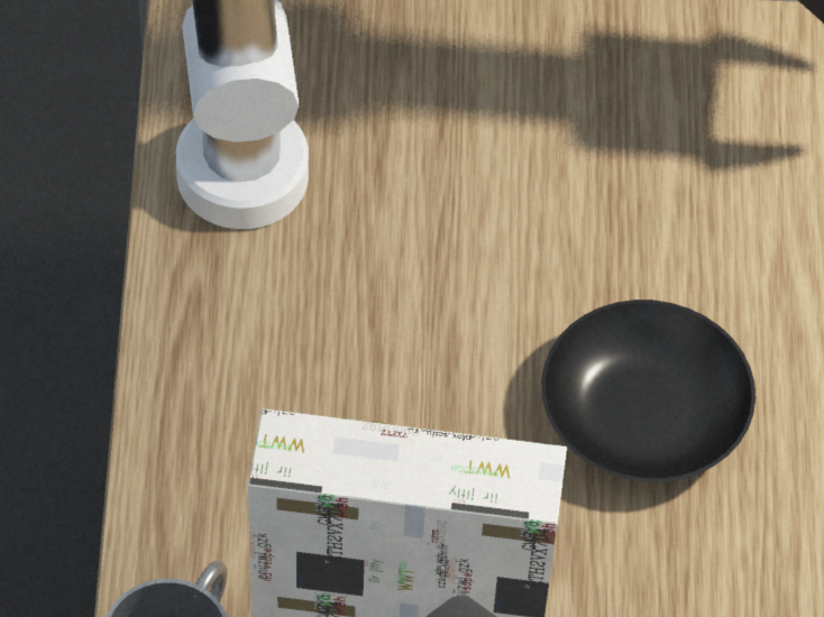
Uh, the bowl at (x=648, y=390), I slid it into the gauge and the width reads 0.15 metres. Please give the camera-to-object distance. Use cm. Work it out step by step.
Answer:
True size ≈ 15.0 cm, as given
Edge pixels: (541, 390), (754, 390)
Size in the image = 754 - 541 = 213 px
Focal length ≈ 3360 px
Depth = focal length · true size / size in the image = 3360 · 15.0 / 213 = 236.6 cm
